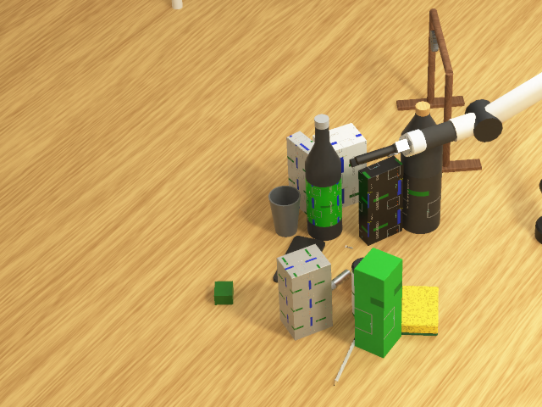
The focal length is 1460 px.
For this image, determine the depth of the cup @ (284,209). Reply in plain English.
About 3.09 meters from the camera.

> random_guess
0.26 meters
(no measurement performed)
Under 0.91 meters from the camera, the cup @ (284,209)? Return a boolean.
false

